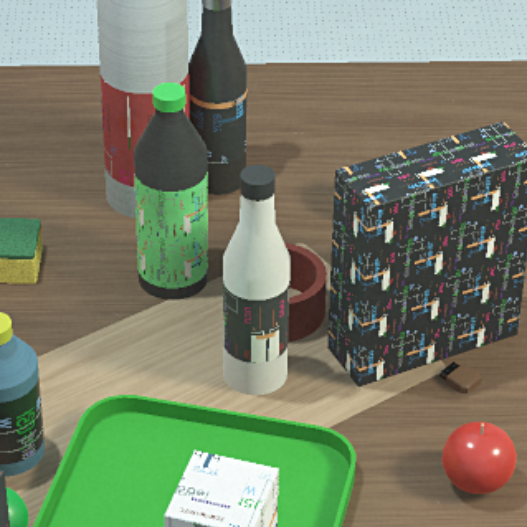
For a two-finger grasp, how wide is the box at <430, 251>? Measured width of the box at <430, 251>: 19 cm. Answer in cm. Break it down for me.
Actual size ~ 19.0 cm, as given
So the width is 19.0 cm.
